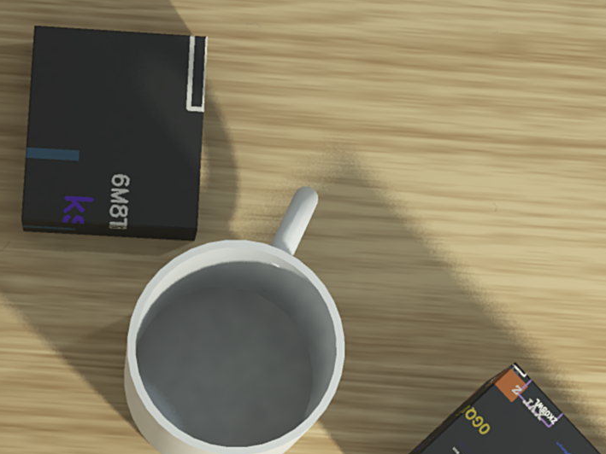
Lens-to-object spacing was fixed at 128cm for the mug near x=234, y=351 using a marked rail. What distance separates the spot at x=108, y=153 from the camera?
about 126cm
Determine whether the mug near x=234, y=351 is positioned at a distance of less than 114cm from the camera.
no
